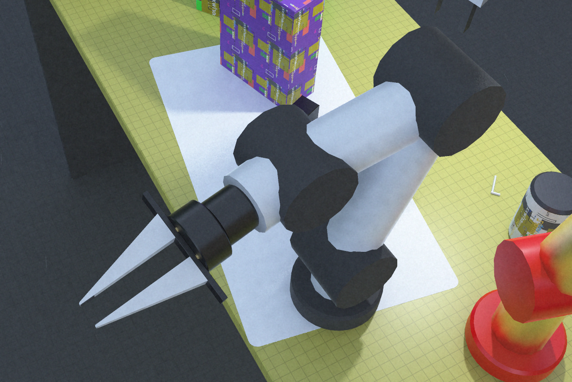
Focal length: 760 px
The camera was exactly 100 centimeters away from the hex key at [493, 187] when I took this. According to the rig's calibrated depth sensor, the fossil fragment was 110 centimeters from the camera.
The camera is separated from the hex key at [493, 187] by 100 centimeters.
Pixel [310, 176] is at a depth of 65.2 centimeters.
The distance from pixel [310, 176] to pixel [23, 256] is 121.3 centimeters.
